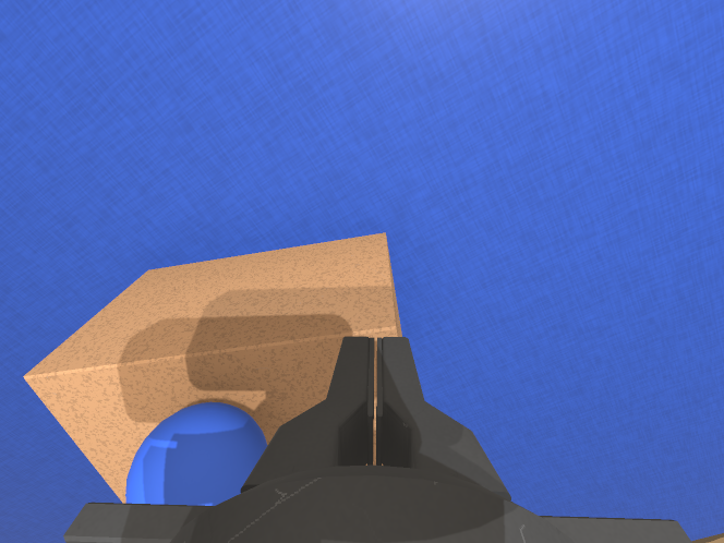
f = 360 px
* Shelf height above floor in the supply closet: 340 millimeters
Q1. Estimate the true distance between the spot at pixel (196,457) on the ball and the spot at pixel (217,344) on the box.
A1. 37 millimeters

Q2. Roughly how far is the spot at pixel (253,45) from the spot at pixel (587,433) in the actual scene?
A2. 322 millimeters

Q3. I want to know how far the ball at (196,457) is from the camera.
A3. 106 millimeters

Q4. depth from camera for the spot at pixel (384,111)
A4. 167 millimeters

